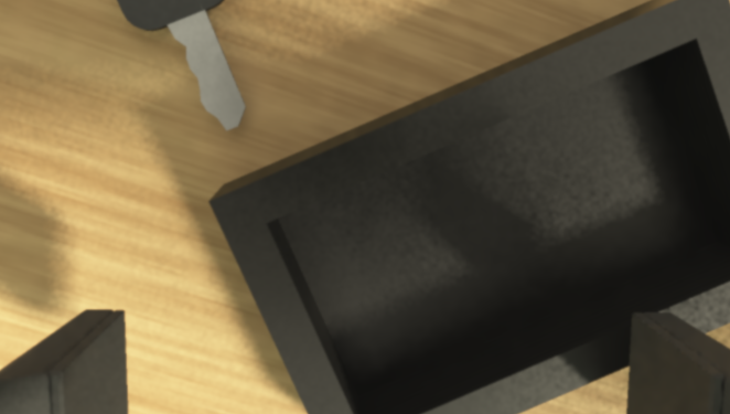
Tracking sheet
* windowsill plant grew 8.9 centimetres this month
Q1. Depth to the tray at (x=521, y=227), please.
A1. 14.9 centimetres.

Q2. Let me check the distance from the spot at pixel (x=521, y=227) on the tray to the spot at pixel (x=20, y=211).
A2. 10.4 centimetres.

